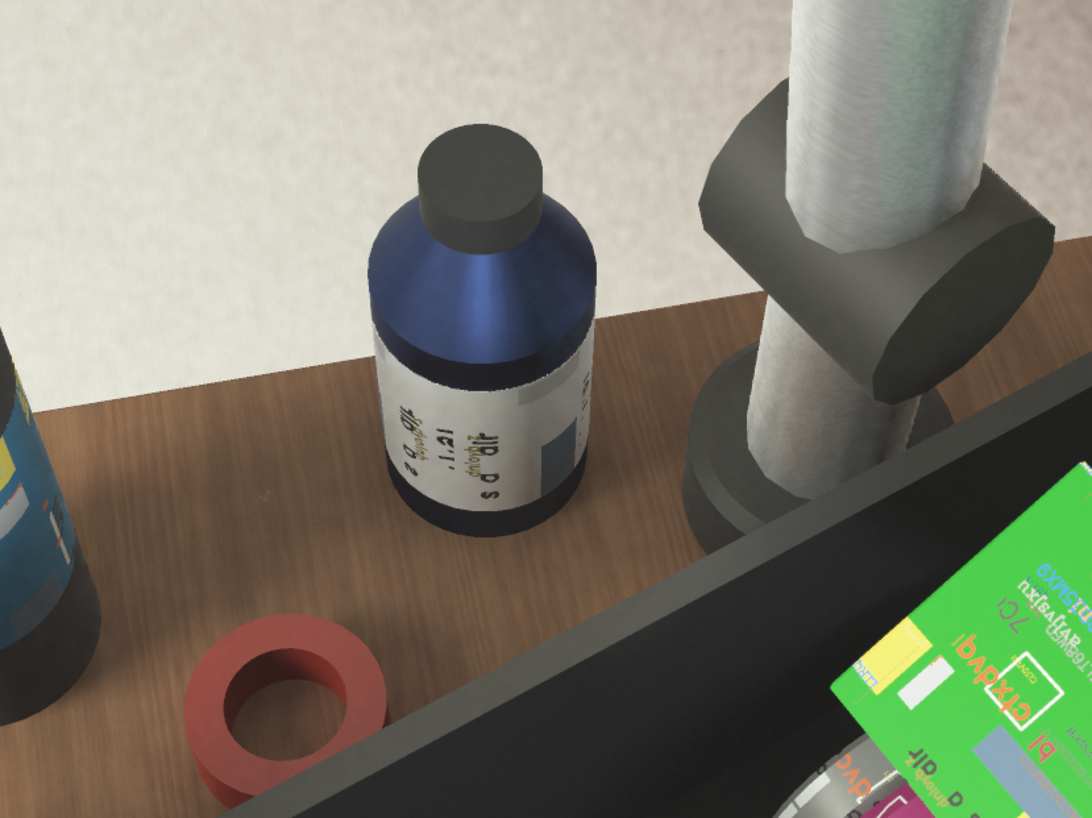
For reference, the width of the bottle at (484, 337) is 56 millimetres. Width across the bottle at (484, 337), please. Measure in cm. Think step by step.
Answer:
True size = 5.6 cm, as given
No estimate is needed, so the answer is 5.6 cm.
